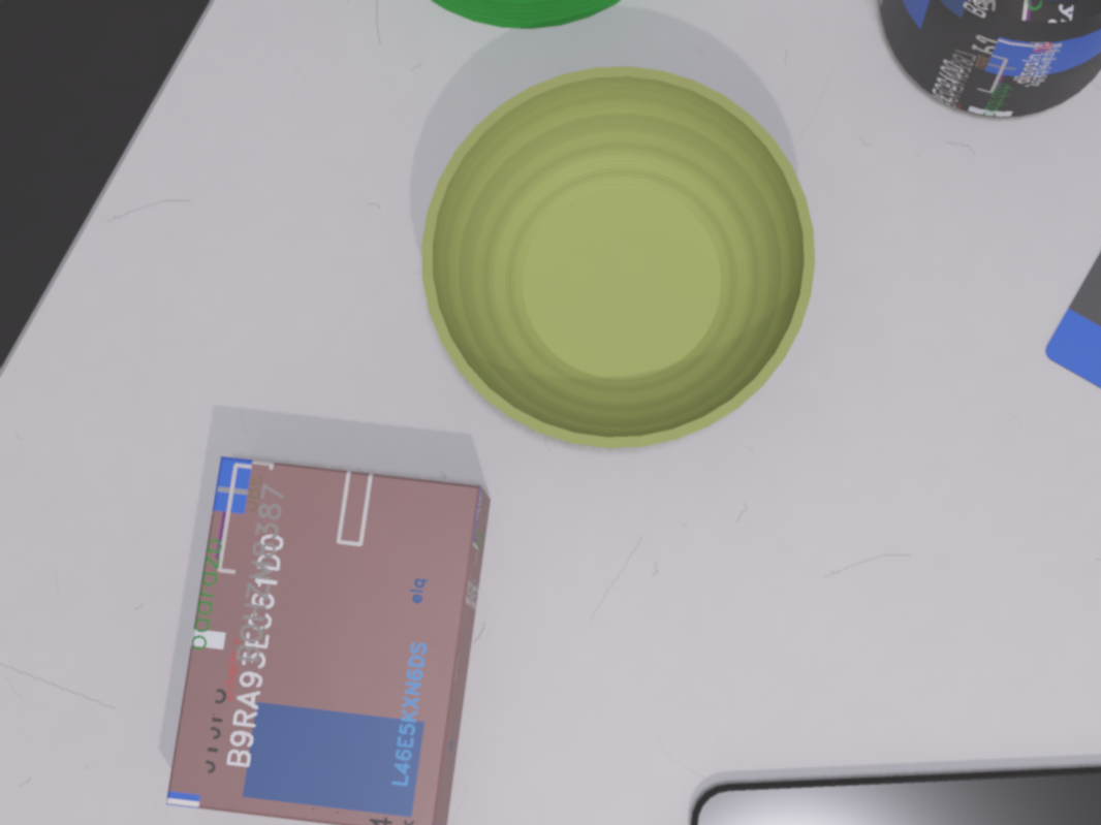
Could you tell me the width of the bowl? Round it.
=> 11 centimeters
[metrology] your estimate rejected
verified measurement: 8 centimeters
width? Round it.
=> 8 centimeters
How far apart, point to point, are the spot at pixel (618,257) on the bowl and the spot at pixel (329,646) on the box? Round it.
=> 10 centimeters
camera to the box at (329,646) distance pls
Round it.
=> 40 centimeters
